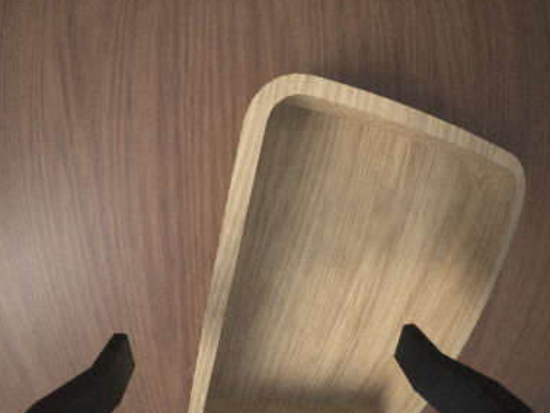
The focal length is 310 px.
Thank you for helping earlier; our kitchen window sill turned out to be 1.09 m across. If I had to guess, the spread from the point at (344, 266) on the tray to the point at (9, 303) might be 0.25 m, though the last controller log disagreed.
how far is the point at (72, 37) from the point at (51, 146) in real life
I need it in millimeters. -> Estimated: 55 millimeters.
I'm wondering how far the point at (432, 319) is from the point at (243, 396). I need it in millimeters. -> approx 121 millimeters
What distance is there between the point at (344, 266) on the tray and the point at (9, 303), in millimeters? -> About 203 millimeters apart.
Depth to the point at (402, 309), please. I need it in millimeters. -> Roughly 161 millimeters.
